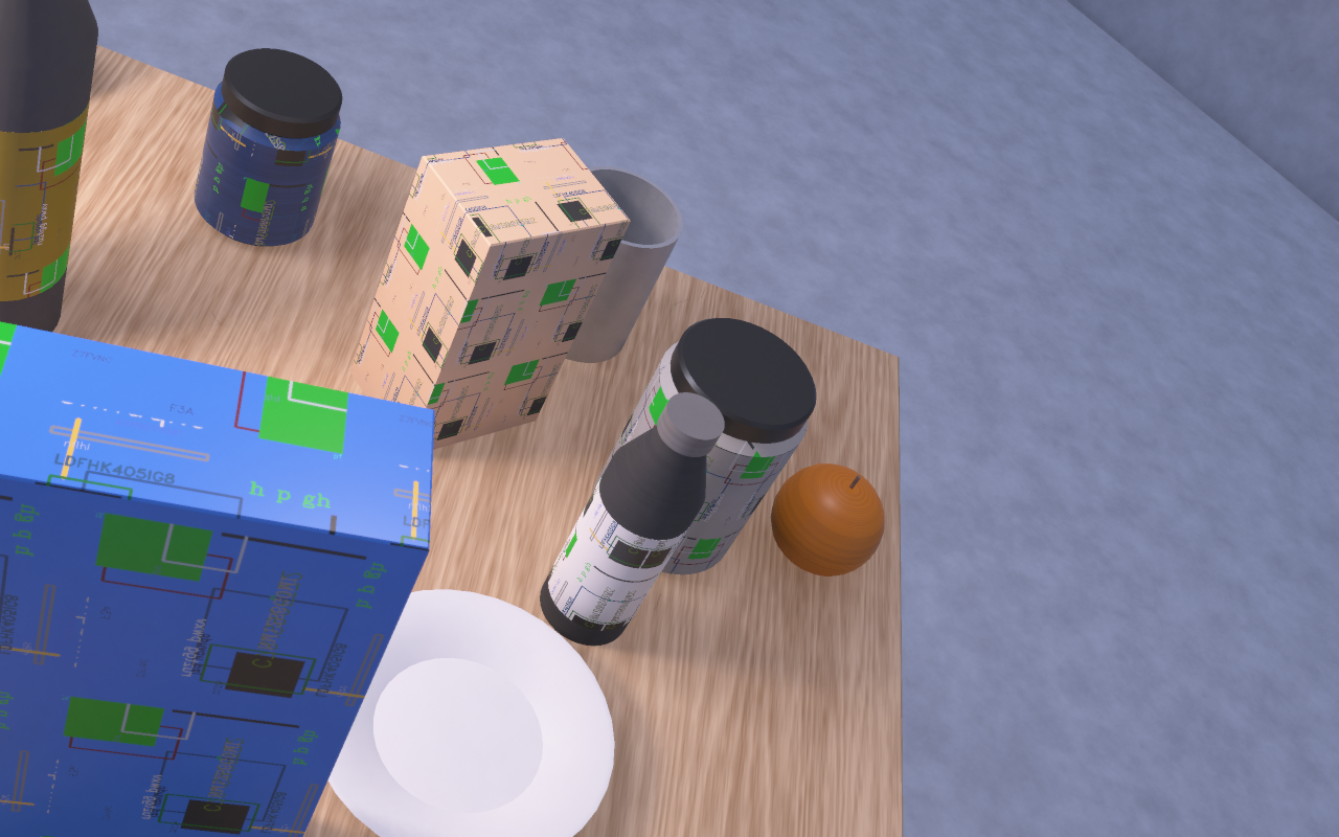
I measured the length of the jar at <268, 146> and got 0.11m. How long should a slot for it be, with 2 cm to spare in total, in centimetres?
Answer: It works out to 13 cm.
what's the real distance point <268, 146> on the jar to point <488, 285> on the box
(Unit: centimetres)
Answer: It comes to 17.6 cm.
